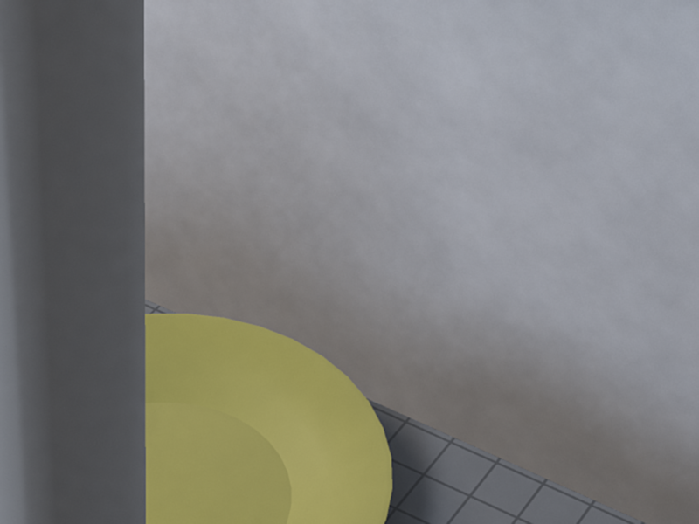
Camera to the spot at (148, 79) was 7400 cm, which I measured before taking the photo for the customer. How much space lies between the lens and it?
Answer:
I think there's been a mix-up: it looks like 136.5 cm, not 7400 cm.
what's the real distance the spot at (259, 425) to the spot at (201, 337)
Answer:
~6.5 cm
